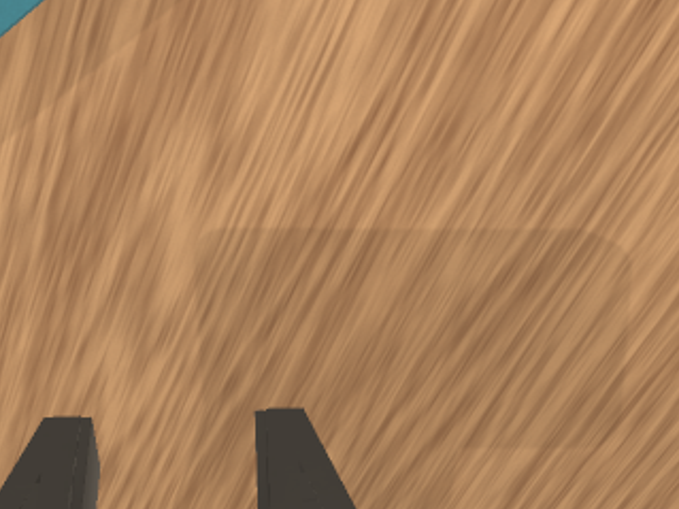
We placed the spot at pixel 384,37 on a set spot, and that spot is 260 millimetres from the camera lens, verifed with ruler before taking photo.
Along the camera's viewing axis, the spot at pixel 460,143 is 280 millimetres out.
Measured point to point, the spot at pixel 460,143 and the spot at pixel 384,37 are 35 millimetres apart.
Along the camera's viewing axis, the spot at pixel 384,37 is 260 millimetres out.
